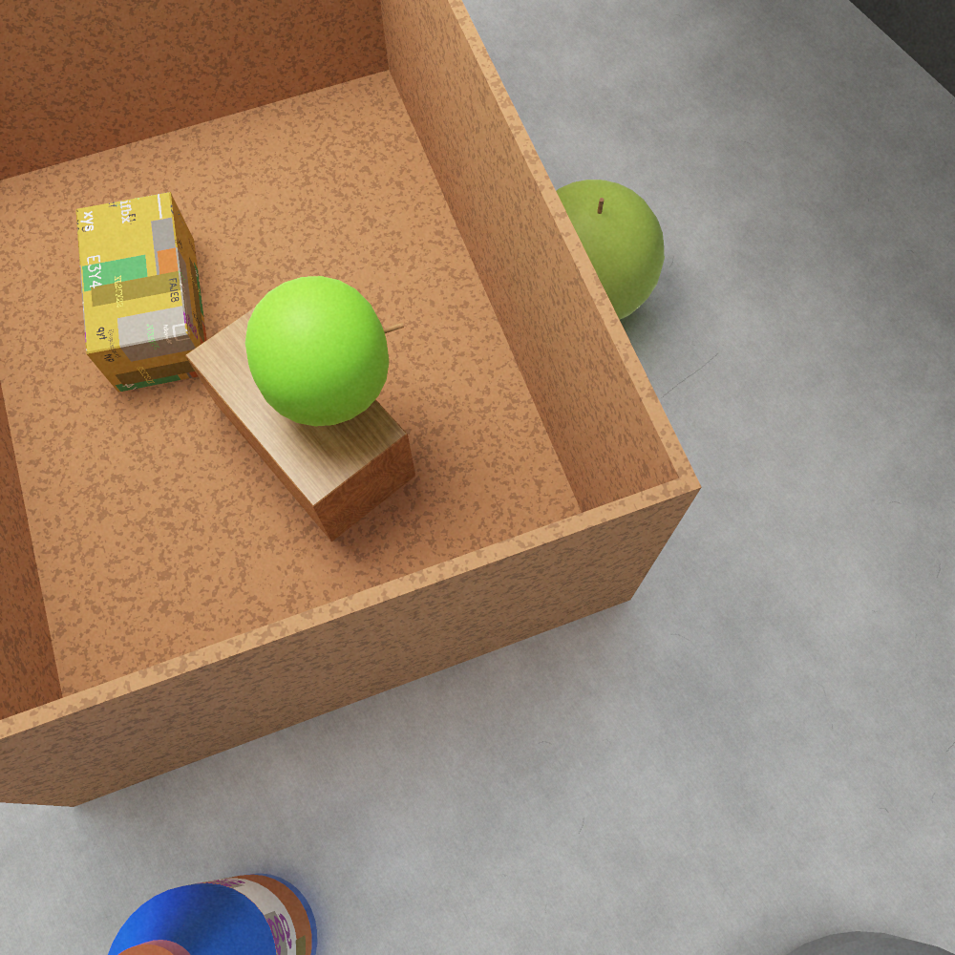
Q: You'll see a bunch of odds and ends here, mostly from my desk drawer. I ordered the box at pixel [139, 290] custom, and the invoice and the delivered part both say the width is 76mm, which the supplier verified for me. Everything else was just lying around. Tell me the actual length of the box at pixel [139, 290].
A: 123mm.
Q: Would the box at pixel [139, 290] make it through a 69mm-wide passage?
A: No.
